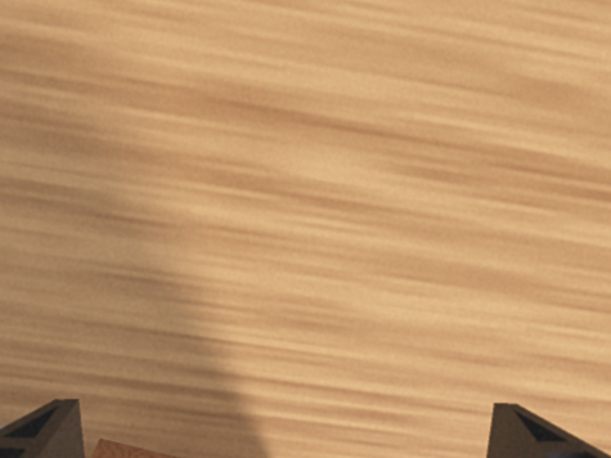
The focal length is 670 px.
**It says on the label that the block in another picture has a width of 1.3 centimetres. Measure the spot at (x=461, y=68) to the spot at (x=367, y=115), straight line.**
2.8 centimetres

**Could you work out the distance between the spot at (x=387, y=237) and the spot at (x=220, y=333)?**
5.9 centimetres

